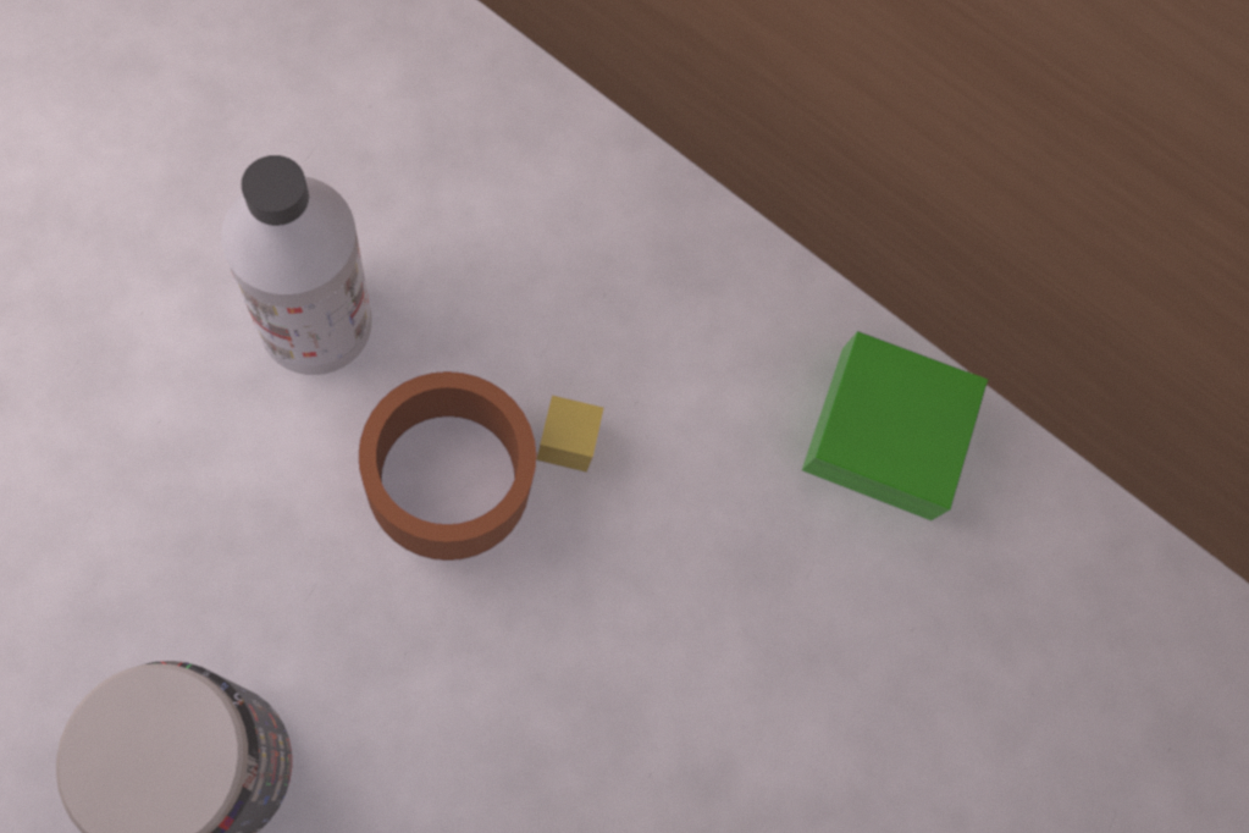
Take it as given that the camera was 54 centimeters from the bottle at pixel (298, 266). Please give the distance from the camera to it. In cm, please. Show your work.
Depth ≈ 54.0 cm (your figure)
No estimate is needed, so the answer is 54.0 cm.
